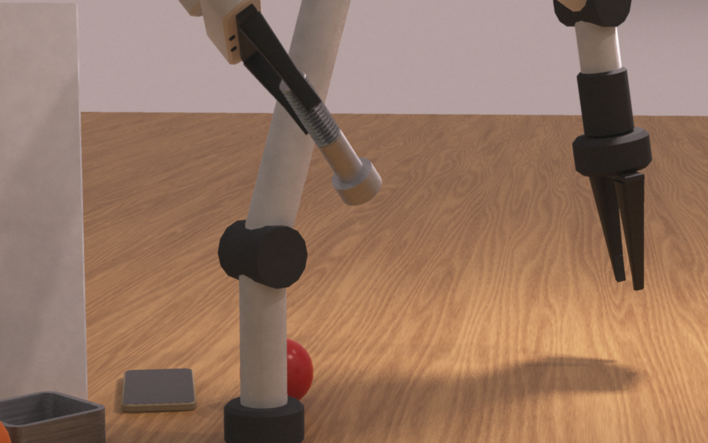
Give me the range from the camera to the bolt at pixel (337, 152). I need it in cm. 105.4 centimeters
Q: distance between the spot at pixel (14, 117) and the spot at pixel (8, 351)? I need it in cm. 21.6 centimeters
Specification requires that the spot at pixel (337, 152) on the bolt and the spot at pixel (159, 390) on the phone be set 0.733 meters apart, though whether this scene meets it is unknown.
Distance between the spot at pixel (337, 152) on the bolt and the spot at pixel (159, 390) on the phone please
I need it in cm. 51.1 centimeters
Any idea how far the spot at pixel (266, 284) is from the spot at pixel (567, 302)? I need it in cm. 77.8 centimeters
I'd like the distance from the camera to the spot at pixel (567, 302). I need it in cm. 198.1 centimeters
